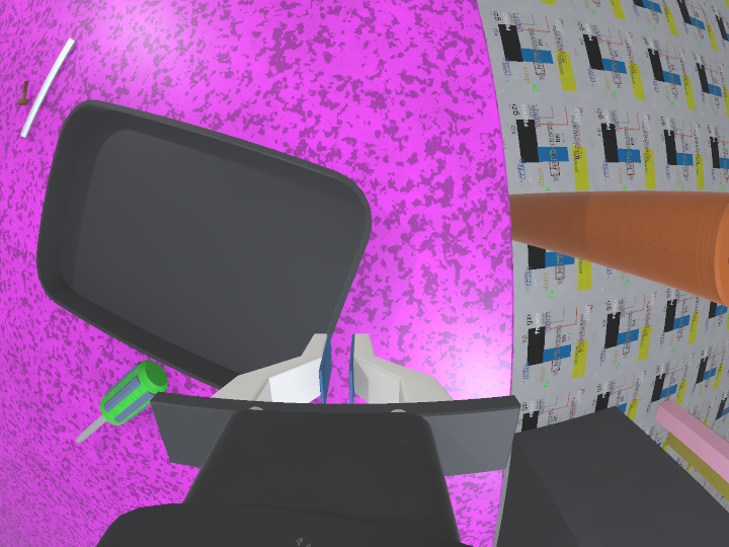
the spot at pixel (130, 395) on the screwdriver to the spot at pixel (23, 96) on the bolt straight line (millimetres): 234
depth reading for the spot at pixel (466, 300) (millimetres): 192
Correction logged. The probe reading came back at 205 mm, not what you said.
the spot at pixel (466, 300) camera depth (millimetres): 205
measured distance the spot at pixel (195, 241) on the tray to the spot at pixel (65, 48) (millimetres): 196
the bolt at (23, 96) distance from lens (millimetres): 170
